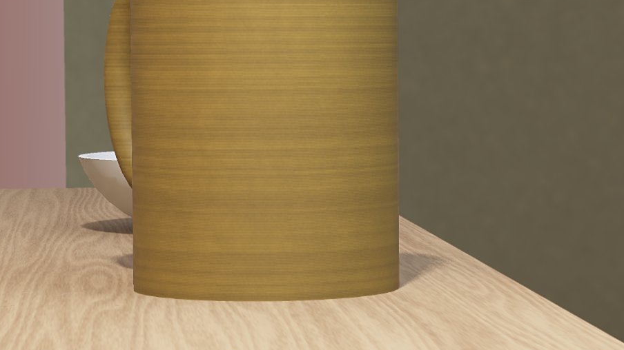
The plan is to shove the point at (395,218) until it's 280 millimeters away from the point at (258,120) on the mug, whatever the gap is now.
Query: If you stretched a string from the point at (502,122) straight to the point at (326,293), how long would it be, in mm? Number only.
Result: 4293
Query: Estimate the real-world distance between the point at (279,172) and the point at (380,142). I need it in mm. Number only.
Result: 34
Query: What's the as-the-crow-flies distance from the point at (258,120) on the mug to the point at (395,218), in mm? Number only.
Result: 55
